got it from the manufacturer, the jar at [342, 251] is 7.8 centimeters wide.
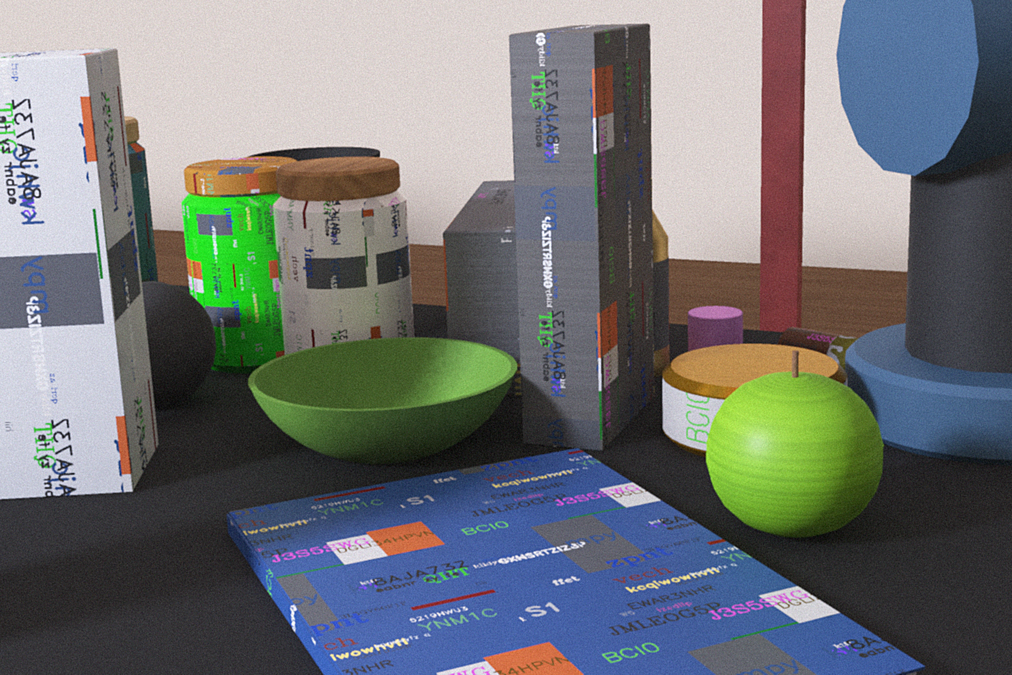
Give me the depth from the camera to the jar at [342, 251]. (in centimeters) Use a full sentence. The jar at [342, 251] has a depth from the camera of 81.7 centimeters.
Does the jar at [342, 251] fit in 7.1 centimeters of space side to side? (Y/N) N
